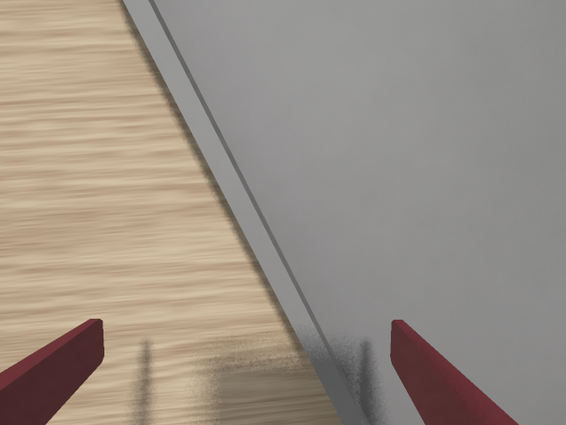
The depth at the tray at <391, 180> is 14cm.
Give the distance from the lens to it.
14cm

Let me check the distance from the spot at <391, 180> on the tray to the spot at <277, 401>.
roughly 10.4cm

